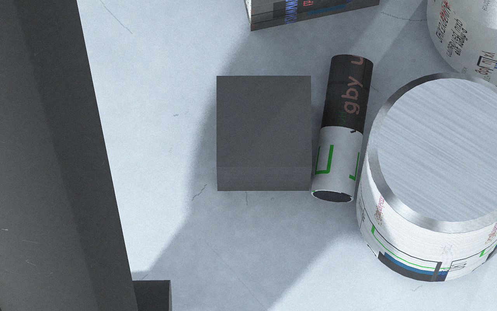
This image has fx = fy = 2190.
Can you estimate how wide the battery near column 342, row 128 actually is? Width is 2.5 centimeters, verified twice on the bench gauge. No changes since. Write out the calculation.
Physical size = 2.5 cm (given)
Answer: 2.5 cm
